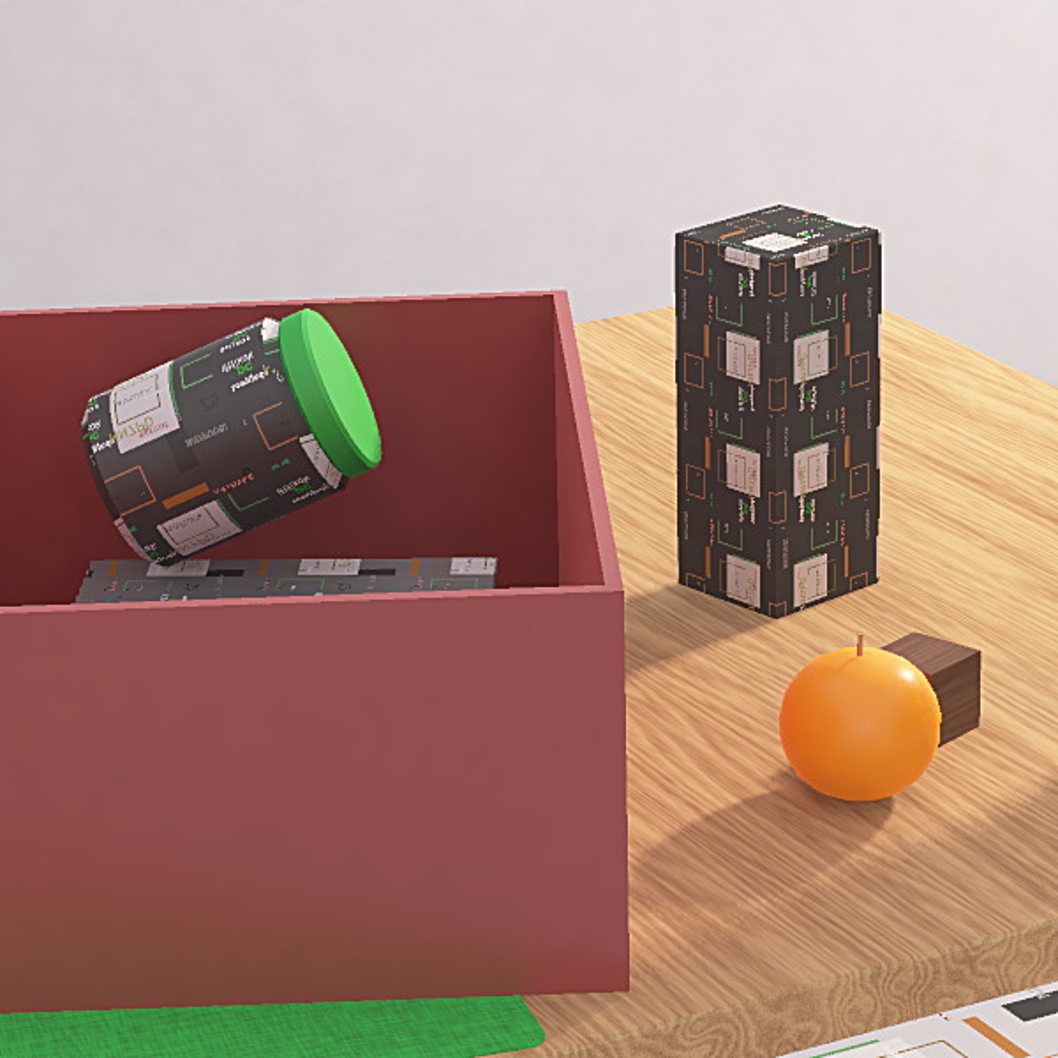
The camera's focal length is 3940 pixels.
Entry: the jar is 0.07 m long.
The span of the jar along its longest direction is 0.07 m.
